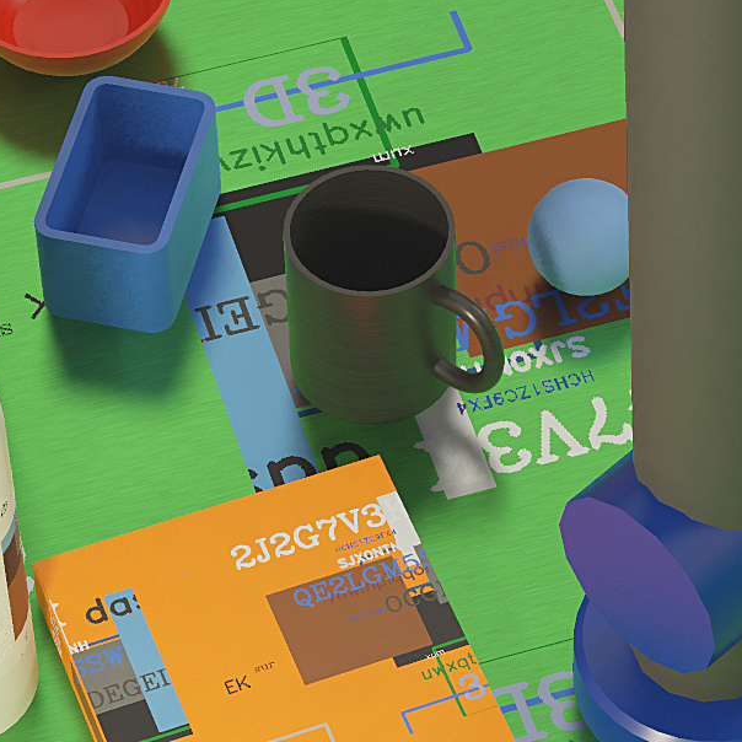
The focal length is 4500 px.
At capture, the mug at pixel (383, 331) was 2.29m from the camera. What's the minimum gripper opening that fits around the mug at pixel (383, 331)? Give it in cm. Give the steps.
Depth = 229.0 cm (from the question)
Edge pixels: (288, 322), (455, 266)
Size in the image = sqrt((455 - 288)^2 + (322 - 266)^2) = 176 px
True size = depth * size in the image / focal length = 229.0 * 176 / 4500 = 9.0 cm
